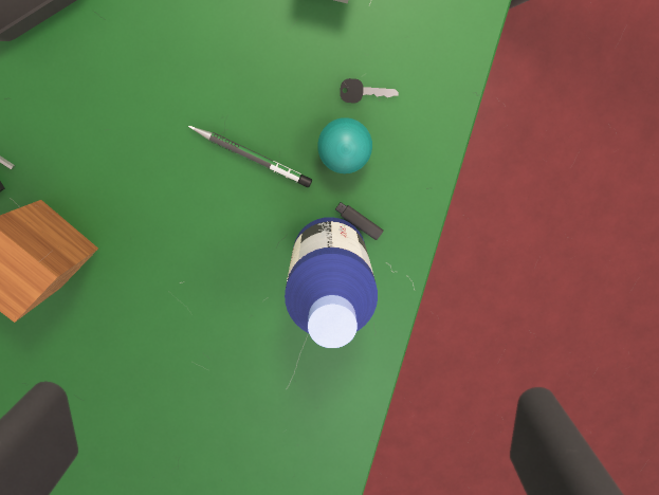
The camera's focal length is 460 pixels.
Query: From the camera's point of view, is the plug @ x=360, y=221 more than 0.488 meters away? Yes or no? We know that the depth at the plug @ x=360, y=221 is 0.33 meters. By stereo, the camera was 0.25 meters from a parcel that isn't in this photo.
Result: No.
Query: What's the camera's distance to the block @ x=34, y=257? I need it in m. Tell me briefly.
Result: The depth is 0.283 meters.
